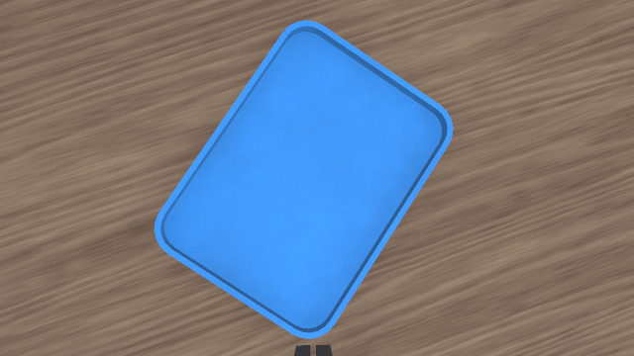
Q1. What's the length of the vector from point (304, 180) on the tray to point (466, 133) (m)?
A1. About 0.101 metres.

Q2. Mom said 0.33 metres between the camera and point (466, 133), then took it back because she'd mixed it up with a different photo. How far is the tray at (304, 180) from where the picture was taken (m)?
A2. 0.293 metres.

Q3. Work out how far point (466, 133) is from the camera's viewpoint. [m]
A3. About 0.305 metres from the camera.

